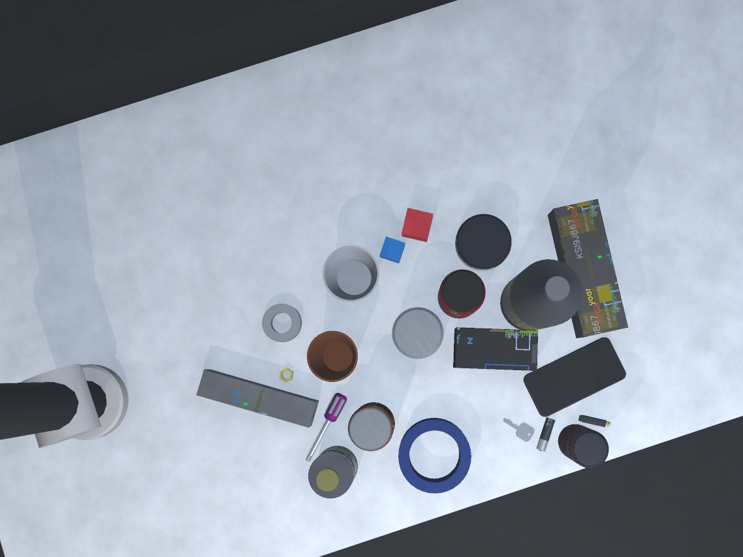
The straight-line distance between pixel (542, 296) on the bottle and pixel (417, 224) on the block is 0.31 m.
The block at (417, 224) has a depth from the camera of 1.49 m.
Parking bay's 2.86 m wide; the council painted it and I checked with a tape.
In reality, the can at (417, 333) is 0.07 m wide.
